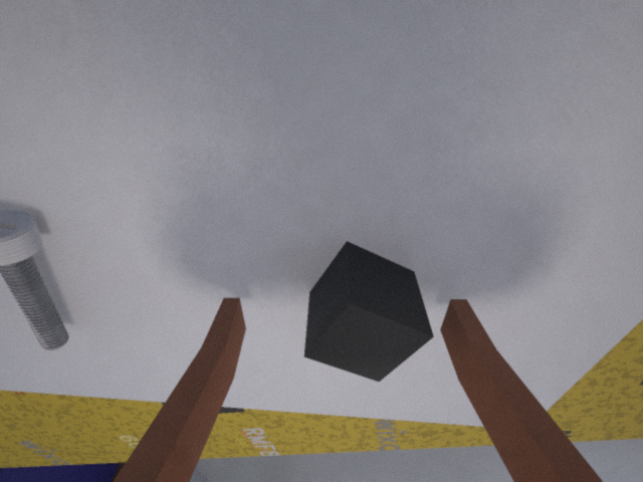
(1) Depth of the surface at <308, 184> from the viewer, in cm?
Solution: It's roughly 12.3 cm from the lens.
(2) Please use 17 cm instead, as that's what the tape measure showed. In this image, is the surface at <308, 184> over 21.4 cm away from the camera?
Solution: No.
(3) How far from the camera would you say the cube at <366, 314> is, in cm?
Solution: 15.6 cm.
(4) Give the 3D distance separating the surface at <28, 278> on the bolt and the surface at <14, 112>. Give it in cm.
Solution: 9.8 cm
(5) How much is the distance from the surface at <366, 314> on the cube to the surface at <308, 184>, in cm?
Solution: It comes to 7.4 cm.
